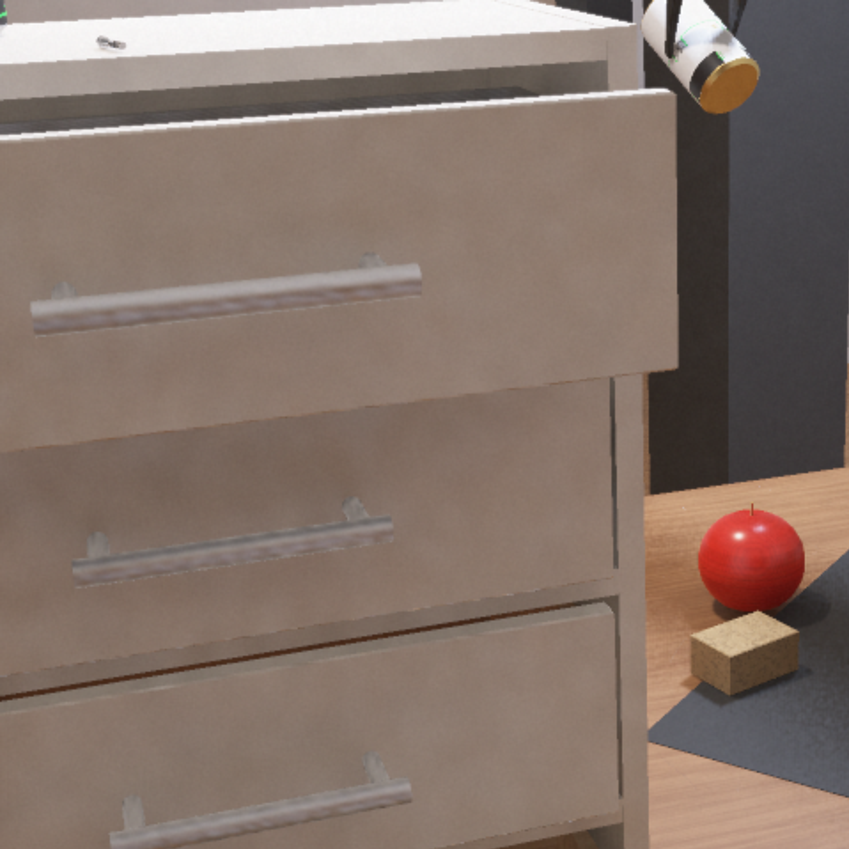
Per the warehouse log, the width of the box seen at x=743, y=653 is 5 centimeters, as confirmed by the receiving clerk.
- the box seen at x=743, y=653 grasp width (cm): 5
